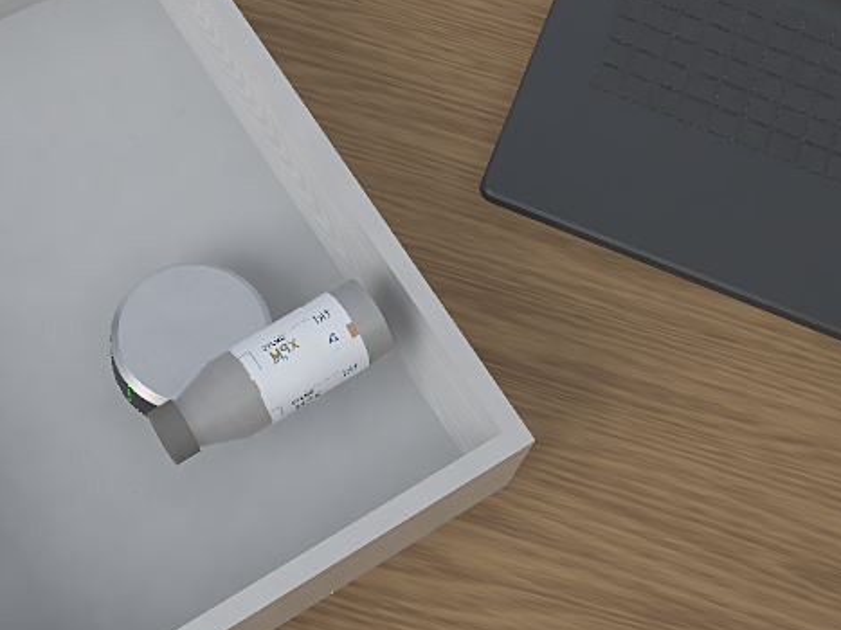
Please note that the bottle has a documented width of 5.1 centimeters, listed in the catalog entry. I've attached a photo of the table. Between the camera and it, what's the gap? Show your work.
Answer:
Actual size: about 5.1 cm (from the question)
Endpoints: (248, 339), (291, 412)
Size in pixels = sqrt((291 - 248)^2 + (412 - 339)^2) = 85 px
Focal length: about 1620 px
Depth = focal length * actual size / size in pixels = 1620 * 5.1 / 85 = 97.2 cm
